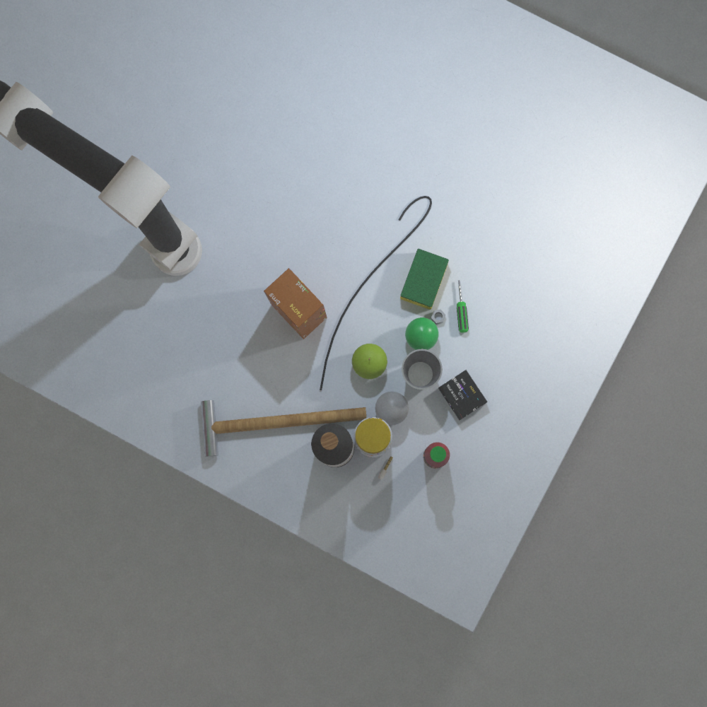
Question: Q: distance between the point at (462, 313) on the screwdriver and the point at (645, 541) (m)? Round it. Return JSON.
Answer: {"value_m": 1.1}

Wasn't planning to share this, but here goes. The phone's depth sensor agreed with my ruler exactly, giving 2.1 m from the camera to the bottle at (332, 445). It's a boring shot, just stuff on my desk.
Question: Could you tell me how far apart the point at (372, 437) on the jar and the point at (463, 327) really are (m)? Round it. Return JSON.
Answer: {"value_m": 0.3}

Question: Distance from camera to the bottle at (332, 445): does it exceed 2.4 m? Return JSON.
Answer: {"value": false}

